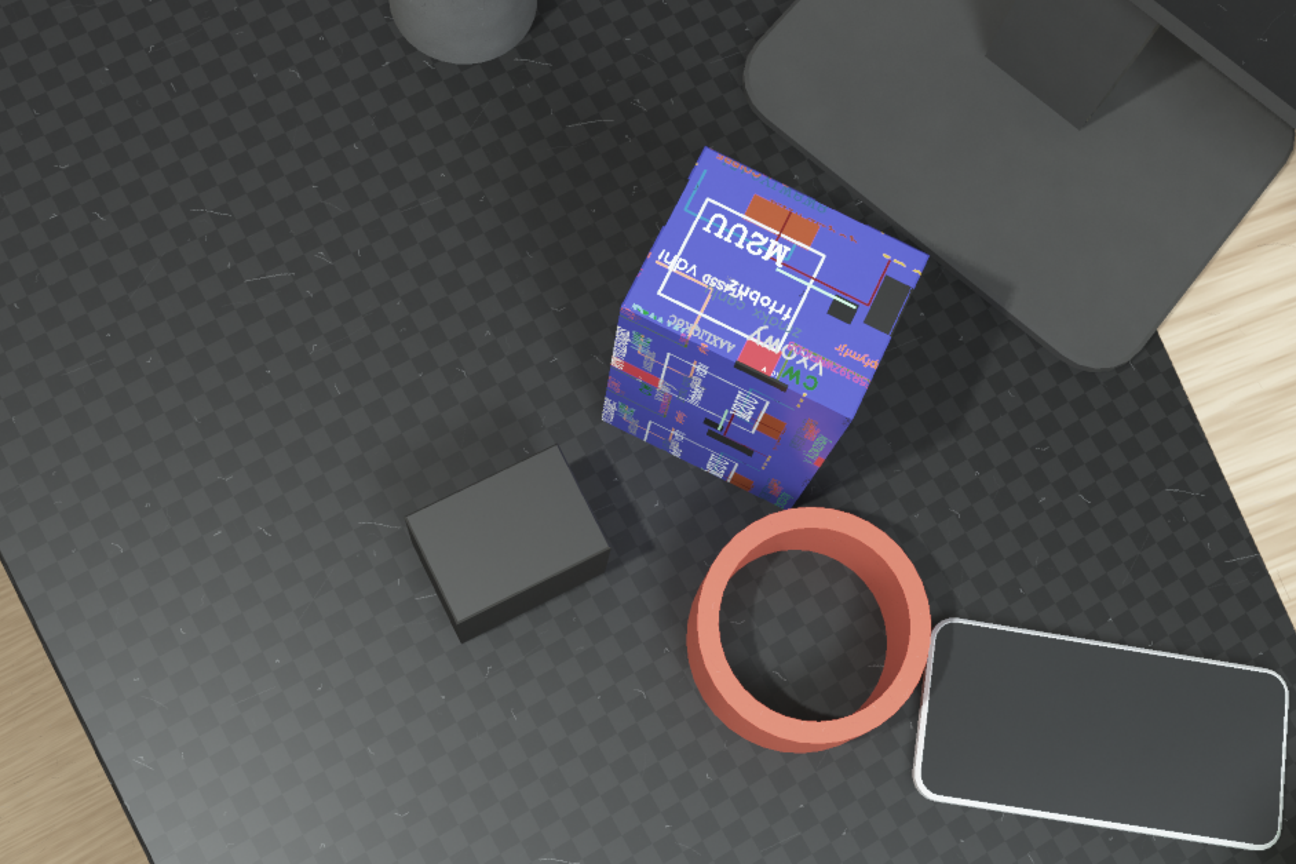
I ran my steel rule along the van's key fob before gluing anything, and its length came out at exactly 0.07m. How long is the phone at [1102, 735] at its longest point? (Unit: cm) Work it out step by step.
Depth ≈ 75.6 cm
Edge pixels: (920, 705), (1284, 762)
Size in pixels = √((1284 − 920)² + (762 − 705)²) = 368 px
Focal length ≈ 1830 px
True size = depth × size in pixels ÷ focal length = 75.6 × 368 ÷ 1830 = 15.2 cm
